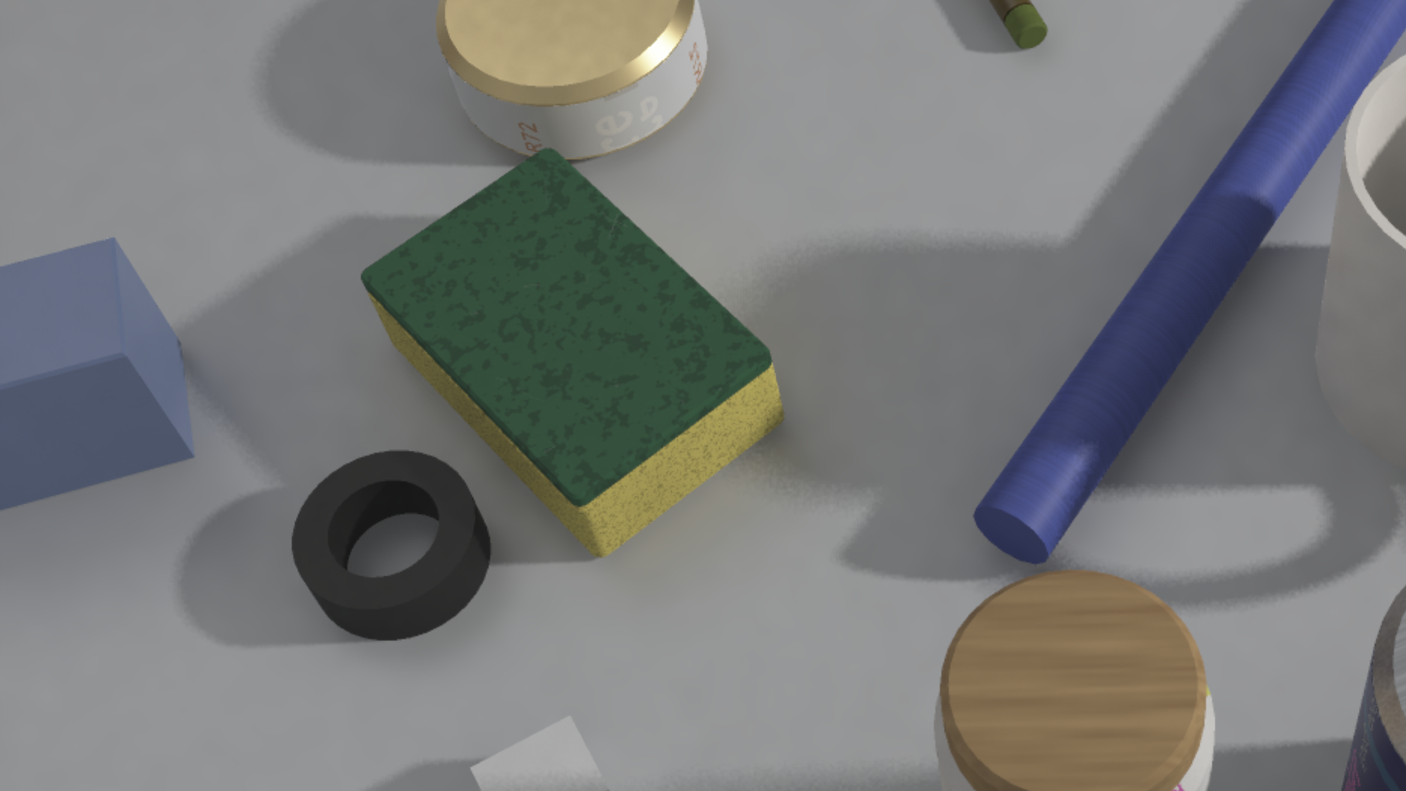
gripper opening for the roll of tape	5 cm.
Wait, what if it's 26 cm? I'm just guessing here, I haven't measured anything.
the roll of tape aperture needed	5 cm.
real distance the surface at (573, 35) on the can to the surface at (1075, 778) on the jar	35 cm.
